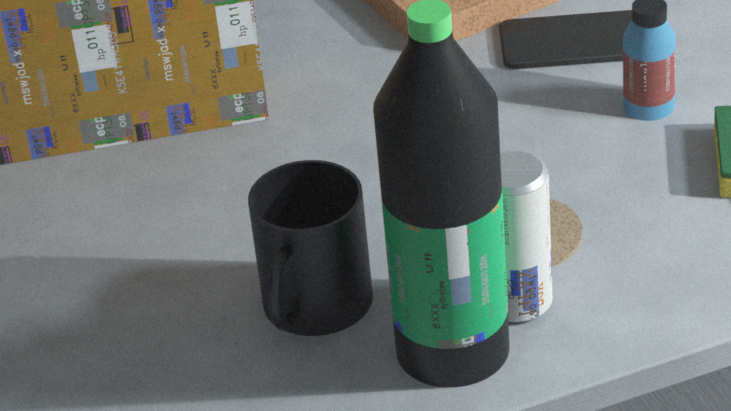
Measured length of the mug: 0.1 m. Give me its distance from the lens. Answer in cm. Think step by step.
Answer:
Real size ≈ 10.0 cm (as stated)
Edges: (300, 161), (322, 335)
Apparent size = √((322 - 300)² + (335 - 161)²) = 175 px
Focal length ≈ 2090 px
Depth = focal length · real size / apparent size = 2090 · 10.0 / 175 = 119.4 cm
